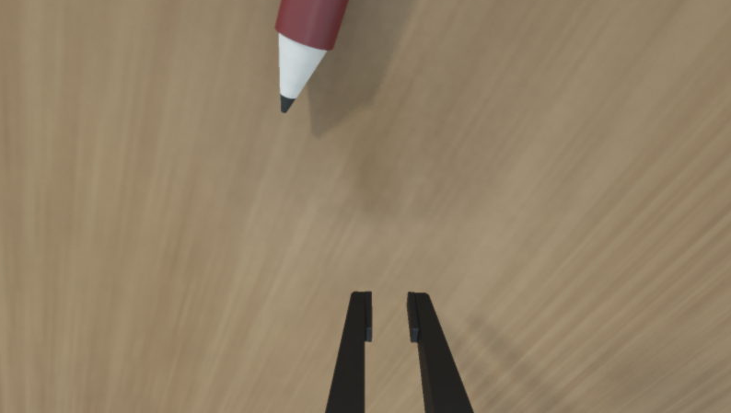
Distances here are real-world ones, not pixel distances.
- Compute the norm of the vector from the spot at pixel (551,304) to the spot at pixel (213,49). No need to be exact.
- 0.17 m
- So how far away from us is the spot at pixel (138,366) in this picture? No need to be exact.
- 0.21 m
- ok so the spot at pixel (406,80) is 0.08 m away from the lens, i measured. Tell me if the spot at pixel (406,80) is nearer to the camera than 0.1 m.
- yes
